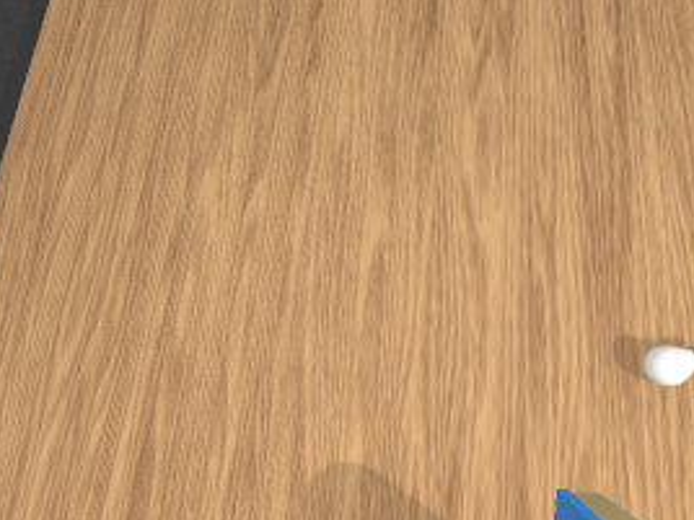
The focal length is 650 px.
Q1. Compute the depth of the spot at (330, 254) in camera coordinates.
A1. ~0.473 metres

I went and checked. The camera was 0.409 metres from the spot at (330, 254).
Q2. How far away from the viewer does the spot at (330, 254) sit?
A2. 0.409 metres

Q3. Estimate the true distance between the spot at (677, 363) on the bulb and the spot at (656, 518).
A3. ~0.077 metres

